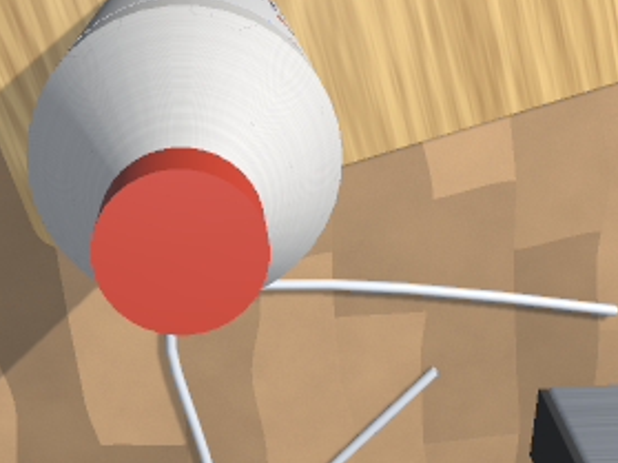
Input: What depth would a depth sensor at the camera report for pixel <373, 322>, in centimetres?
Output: 35.6 centimeters
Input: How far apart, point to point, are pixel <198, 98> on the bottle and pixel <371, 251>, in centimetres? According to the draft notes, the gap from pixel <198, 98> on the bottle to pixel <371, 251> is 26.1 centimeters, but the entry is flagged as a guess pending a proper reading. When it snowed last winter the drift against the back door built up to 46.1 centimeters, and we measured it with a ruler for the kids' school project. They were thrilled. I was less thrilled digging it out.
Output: 17.9 centimeters
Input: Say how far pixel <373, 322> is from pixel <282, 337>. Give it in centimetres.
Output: 3.5 centimeters
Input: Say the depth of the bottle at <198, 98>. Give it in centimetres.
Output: 17.6 centimeters
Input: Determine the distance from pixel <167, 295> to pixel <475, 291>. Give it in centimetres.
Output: 21.3 centimeters
